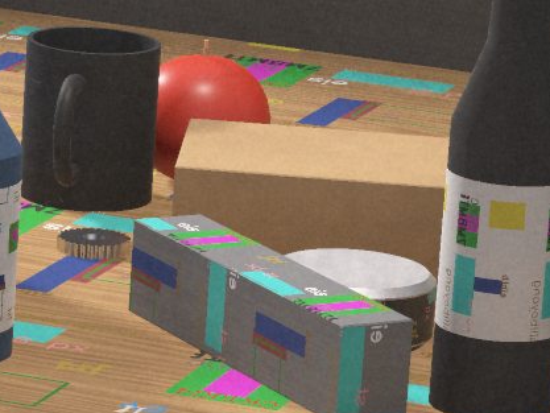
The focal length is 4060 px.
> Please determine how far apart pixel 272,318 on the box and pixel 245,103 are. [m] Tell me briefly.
About 0.39 m apart.
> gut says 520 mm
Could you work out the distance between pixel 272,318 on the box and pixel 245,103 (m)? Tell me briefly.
Roughly 0.39 m.
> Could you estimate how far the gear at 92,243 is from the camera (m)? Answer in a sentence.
That's 2.16 m.
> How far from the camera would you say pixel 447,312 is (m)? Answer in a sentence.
It's roughly 1.91 m from the lens.
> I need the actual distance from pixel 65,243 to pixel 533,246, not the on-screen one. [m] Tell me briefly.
About 0.35 m, straight-line.
